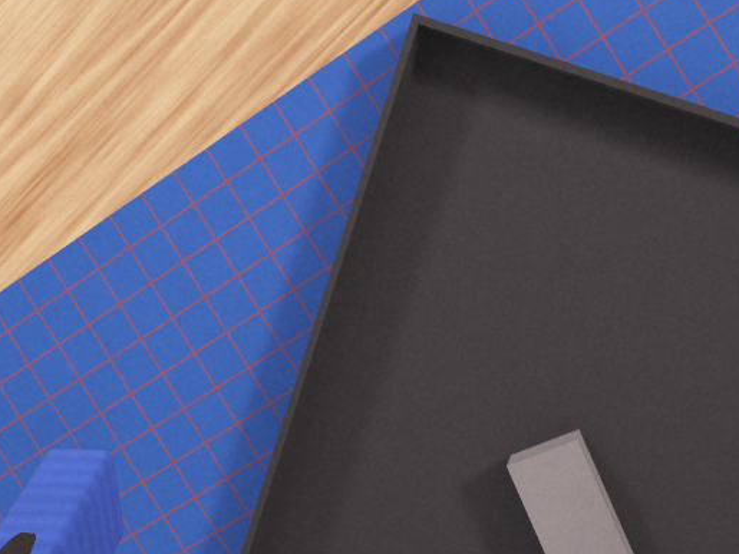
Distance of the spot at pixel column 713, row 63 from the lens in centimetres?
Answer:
32.6
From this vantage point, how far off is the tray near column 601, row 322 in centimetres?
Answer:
34.1
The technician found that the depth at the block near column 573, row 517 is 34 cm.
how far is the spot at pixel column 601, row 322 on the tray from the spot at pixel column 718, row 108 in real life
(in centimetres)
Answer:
8.1
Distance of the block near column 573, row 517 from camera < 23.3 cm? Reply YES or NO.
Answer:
NO.
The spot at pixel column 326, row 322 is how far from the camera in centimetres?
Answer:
35.9
